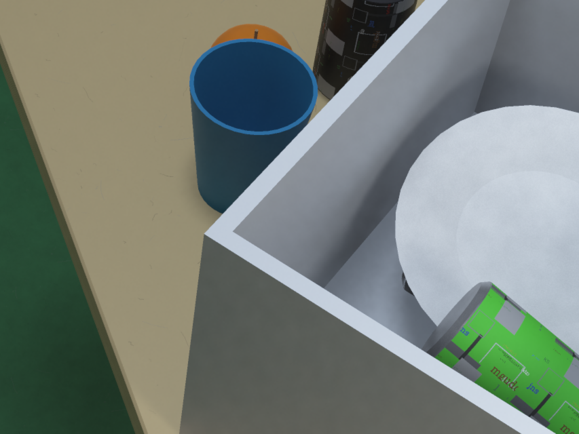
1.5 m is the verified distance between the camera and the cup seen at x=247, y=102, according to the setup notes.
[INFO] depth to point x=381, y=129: 1.335 m
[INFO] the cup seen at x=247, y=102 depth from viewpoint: 1.5 m
